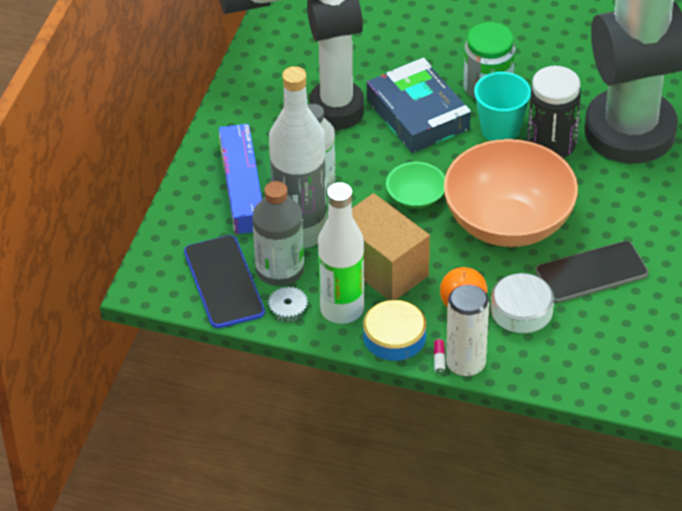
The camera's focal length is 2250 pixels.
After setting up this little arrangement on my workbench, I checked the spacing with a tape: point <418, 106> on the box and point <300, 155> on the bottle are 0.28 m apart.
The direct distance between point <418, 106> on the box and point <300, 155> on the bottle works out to 0.28 m.
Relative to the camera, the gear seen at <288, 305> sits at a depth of 2.61 m.
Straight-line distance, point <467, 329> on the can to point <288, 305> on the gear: 0.24 m.
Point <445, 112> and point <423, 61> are 0.1 m apart.
